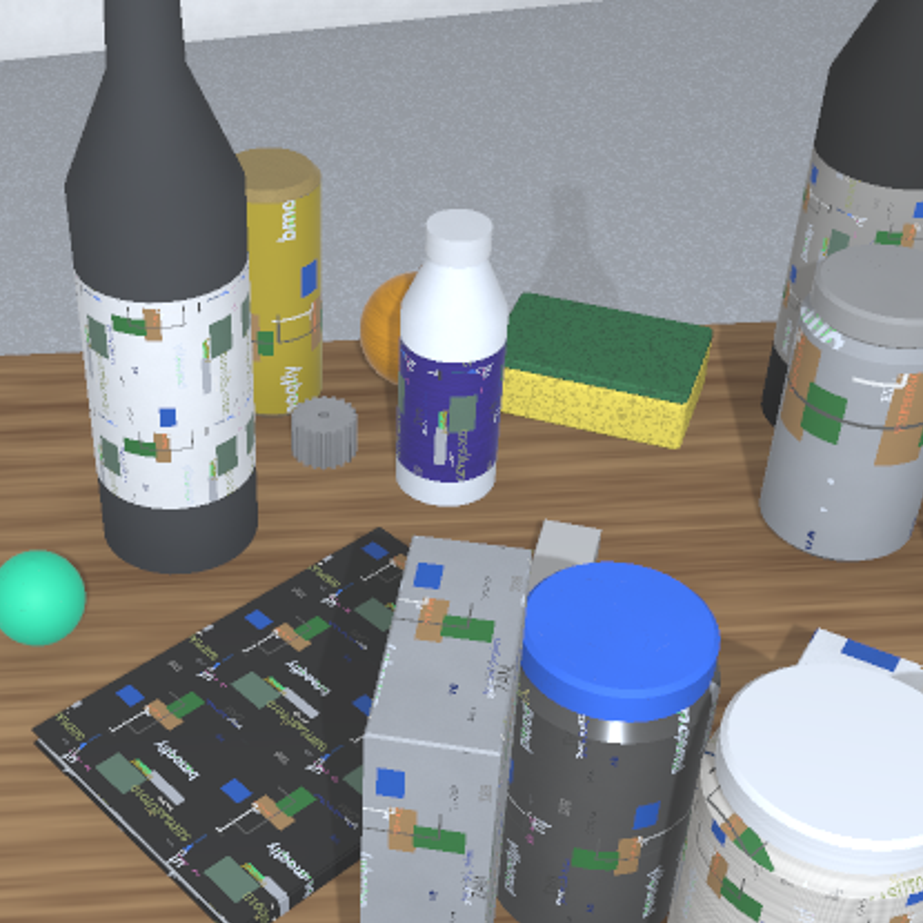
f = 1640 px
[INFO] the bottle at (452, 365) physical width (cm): 4.9
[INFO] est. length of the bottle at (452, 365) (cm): 14.8
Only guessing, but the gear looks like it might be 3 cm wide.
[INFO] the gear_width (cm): 3.2
